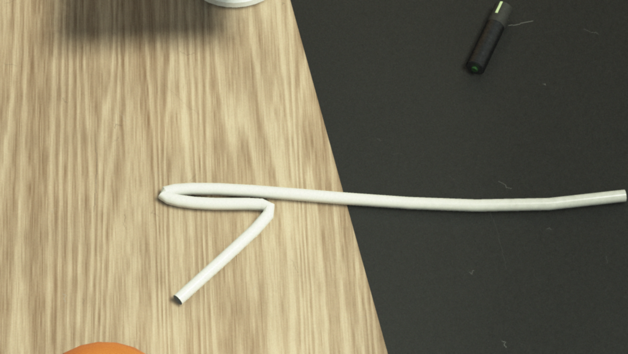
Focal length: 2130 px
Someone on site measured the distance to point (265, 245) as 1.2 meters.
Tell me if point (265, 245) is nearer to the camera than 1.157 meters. No
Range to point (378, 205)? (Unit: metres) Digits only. 1.208
